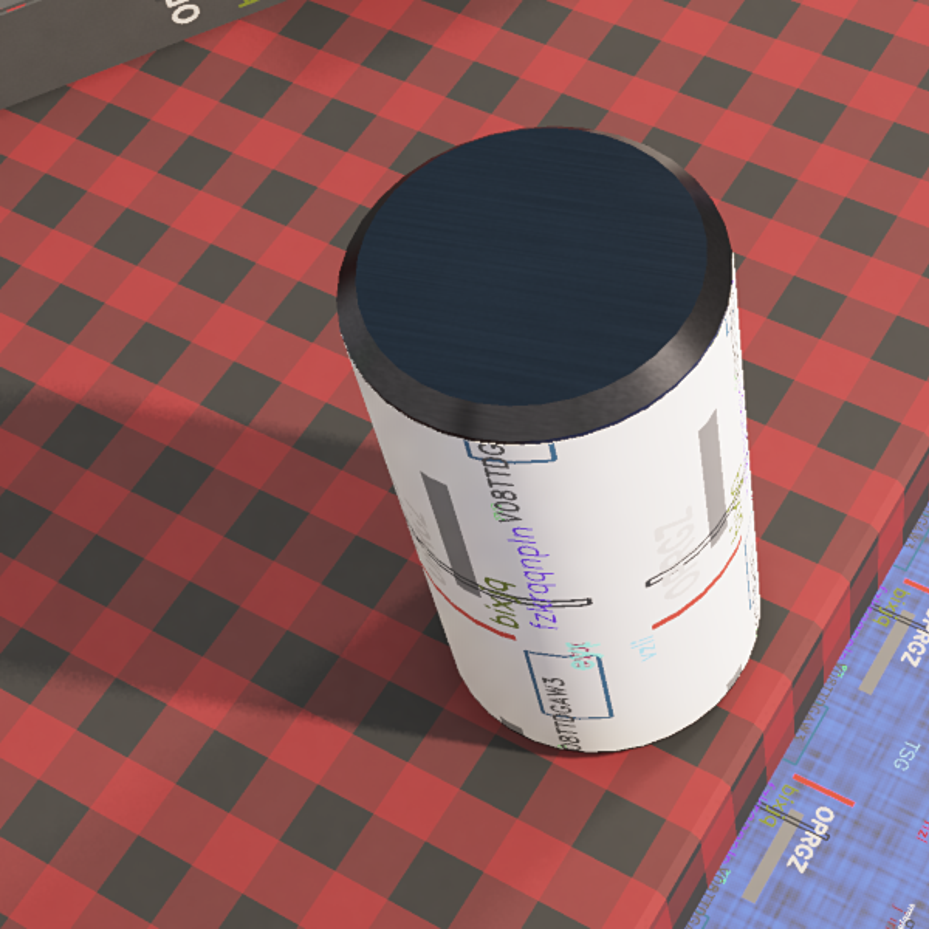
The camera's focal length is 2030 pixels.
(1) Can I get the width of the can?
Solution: 0.063 m or so.
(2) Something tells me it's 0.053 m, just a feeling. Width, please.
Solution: About 0.063 m across.
